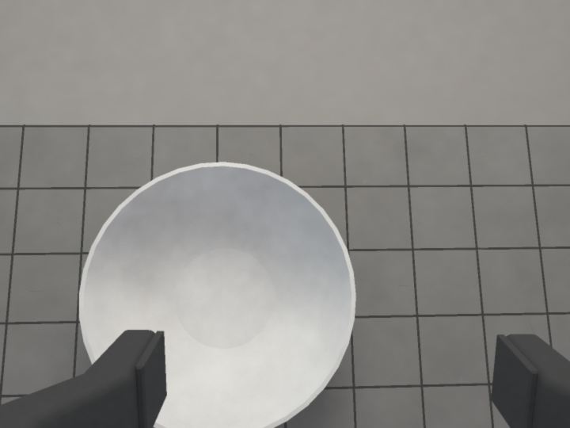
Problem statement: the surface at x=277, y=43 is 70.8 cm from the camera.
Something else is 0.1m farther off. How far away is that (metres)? 0.808m
